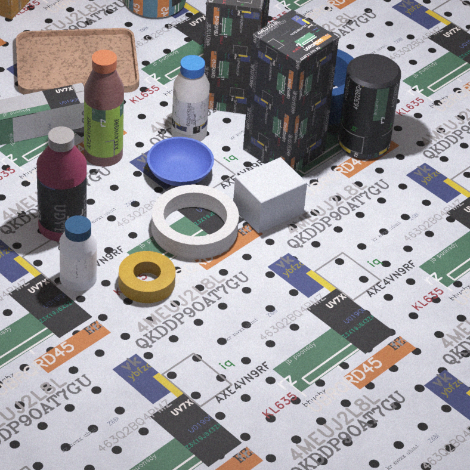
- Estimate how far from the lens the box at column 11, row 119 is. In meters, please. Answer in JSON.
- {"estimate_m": 2.21}
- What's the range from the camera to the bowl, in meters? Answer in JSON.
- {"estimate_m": 2.21}
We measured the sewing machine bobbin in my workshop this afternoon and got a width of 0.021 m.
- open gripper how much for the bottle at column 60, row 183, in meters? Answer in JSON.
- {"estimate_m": 0.06}
